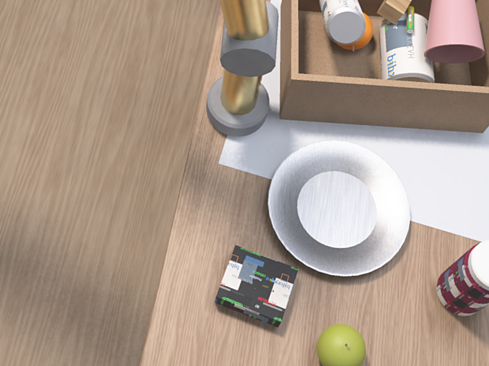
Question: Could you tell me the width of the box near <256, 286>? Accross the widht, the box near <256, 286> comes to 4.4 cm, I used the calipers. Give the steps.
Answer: True size = 4.4 cm (given)
Answer: 4.4 cm
